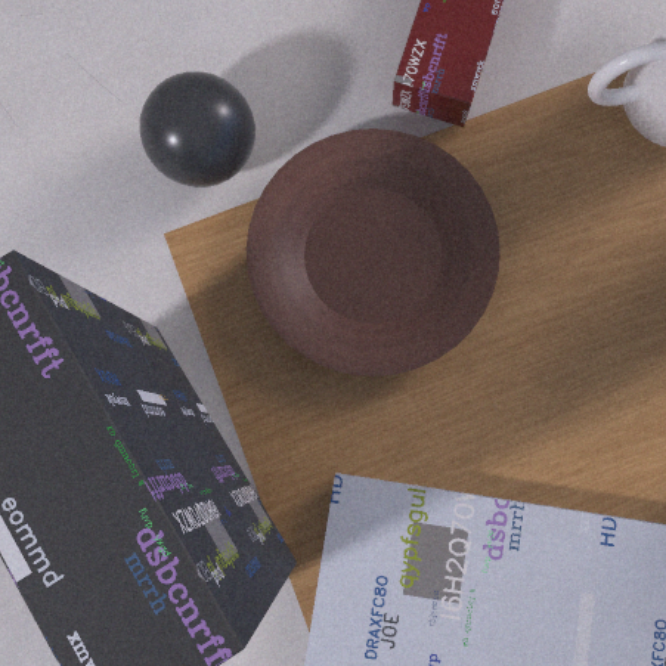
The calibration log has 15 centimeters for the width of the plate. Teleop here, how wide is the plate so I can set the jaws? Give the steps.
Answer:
Physical size = 15.0 cm (as stated)
No estimate is needed, so the answer is 15.0 cm.
